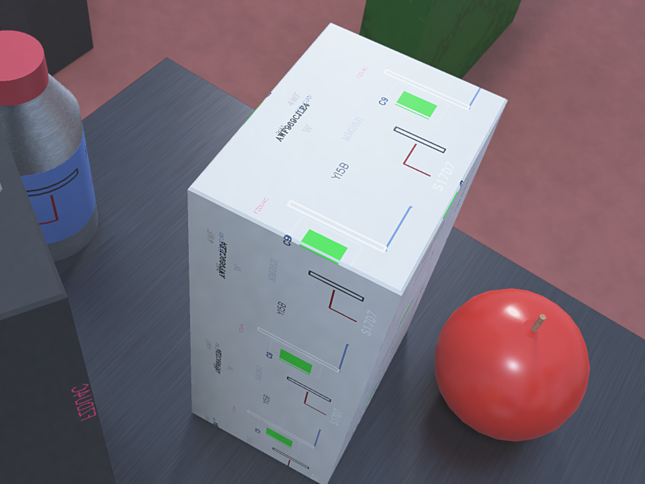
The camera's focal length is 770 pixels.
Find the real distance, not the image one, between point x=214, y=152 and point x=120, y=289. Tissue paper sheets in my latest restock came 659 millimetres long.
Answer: about 102 millimetres
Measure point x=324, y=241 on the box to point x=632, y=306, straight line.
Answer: about 1360 millimetres
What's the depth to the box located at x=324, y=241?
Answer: about 212 millimetres
